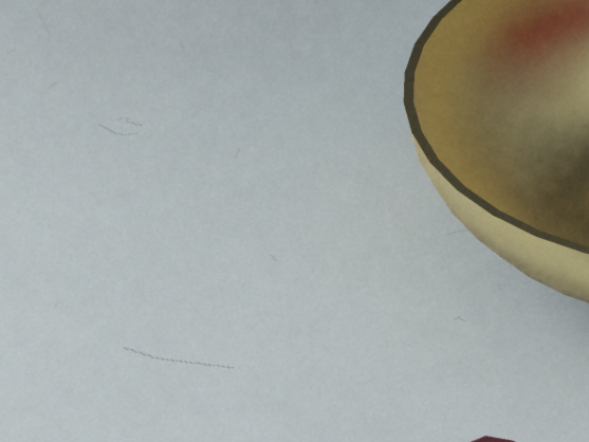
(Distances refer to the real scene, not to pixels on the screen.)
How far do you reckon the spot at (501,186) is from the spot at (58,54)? 0.17 m
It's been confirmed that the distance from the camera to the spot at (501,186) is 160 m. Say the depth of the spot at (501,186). It looks closer to 1.111 m, so I'd double-check that 160 m.
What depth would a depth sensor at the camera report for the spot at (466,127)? 1.118 m
